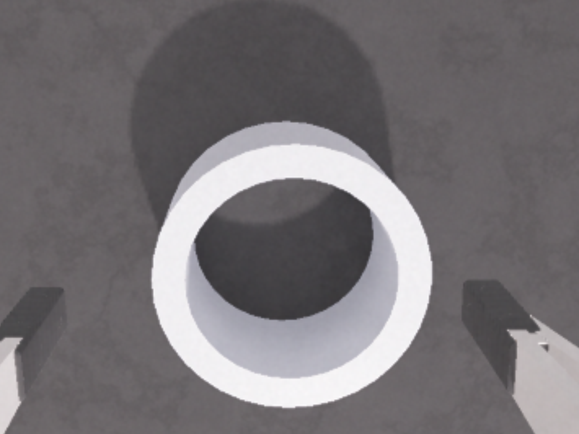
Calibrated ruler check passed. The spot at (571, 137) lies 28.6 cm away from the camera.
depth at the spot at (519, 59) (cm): 27.5
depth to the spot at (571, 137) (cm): 28.6
